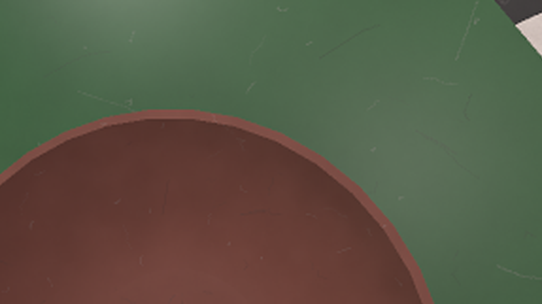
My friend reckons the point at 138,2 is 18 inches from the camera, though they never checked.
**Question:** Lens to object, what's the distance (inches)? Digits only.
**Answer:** 10.4

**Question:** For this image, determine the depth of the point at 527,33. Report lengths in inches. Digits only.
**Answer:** 10.3

